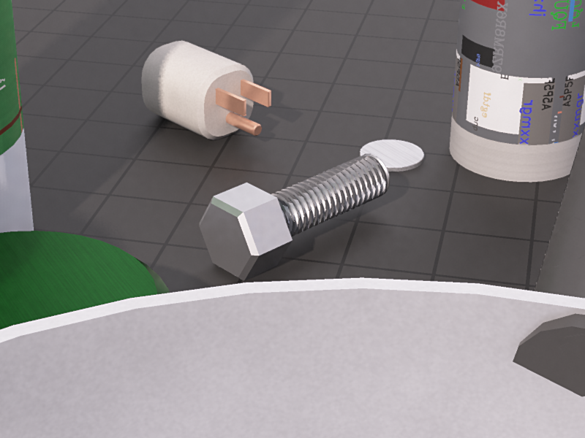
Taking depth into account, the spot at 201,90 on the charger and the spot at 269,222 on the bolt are 101mm apart.
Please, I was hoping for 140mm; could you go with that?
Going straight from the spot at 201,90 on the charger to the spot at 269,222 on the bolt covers 101mm.
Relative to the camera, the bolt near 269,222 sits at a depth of 411mm.
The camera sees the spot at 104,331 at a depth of 188mm.
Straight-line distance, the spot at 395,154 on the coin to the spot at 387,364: 300mm.
